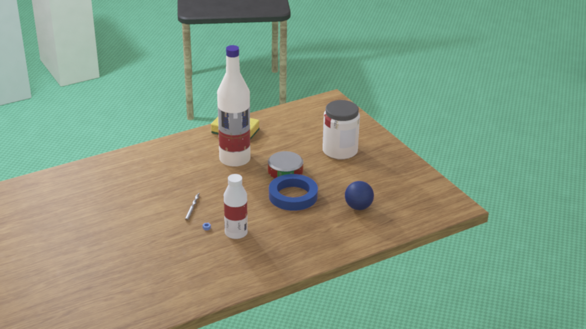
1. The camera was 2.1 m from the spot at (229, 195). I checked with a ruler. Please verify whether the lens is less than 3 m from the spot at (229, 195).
yes
